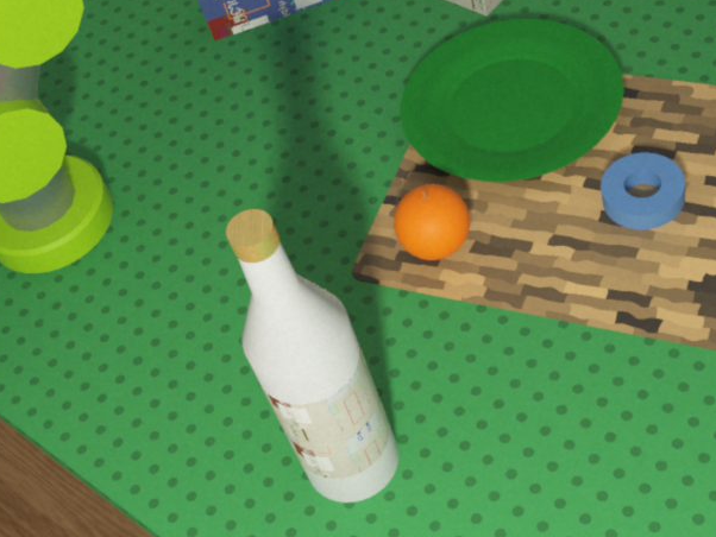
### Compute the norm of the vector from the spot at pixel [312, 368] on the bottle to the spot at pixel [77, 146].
22 inches

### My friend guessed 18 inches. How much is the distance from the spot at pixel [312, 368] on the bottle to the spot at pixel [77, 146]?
22 inches

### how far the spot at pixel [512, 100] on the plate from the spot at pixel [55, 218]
17.5 inches

